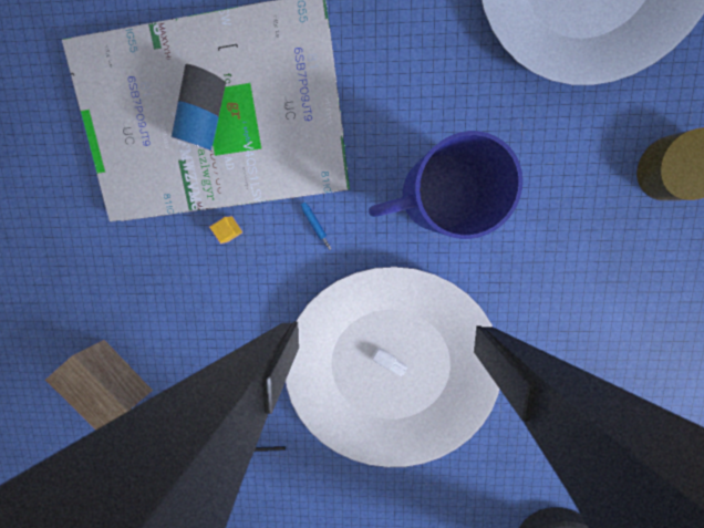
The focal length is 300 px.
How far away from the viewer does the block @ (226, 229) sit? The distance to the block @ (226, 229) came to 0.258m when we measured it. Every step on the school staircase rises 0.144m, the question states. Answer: 0.258m
